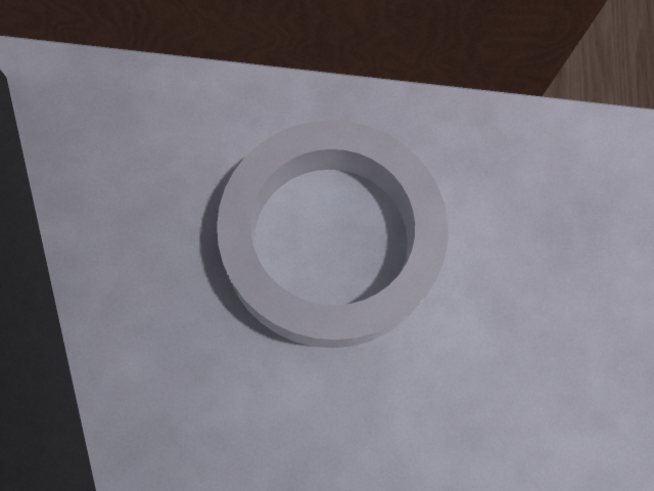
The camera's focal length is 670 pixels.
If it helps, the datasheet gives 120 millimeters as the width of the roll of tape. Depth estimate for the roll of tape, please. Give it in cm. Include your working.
True span = 12.0 cm (given)
Opposite edges: (251, 151), (412, 312)
Span in pixels = sqrt((412 - 251)^2 + (312 - 151)^2) = 228 px
Depth = focal length * true span / span in pixels = 670 * 12.0 / 228 = 35.3 cm
